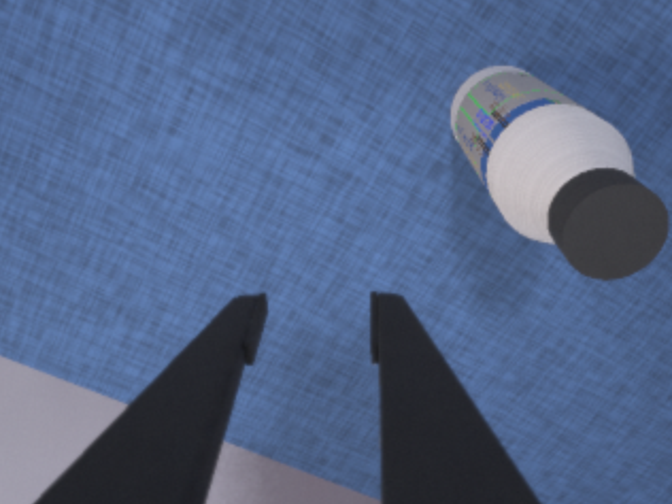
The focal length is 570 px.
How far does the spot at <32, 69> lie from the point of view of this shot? 266 millimeters
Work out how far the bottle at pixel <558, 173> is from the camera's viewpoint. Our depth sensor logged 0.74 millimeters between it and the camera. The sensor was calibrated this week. 0.74 millimeters can't be right. It looks like about 166 millimeters.
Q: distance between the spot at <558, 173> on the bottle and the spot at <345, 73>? 131 millimeters
